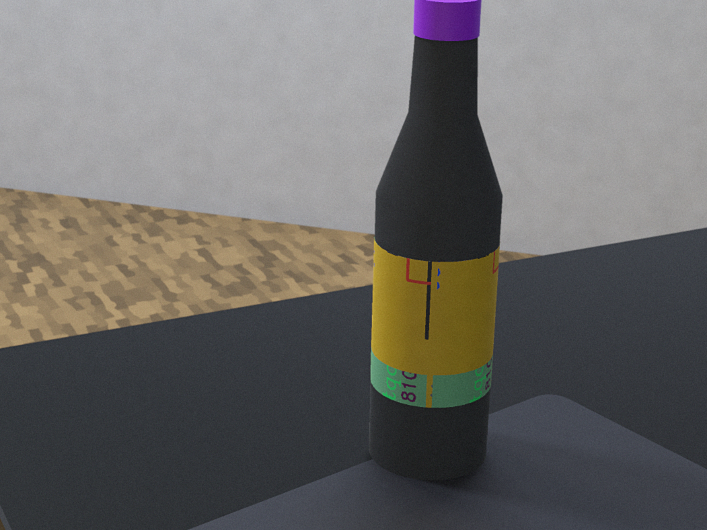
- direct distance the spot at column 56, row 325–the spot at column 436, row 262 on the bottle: 233.3 centimetres
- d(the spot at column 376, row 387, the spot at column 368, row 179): 271 centimetres
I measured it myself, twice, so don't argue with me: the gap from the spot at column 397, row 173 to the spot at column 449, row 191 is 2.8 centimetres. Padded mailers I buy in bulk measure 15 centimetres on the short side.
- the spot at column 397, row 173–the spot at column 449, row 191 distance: 2.8 centimetres
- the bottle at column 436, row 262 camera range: 65.2 centimetres
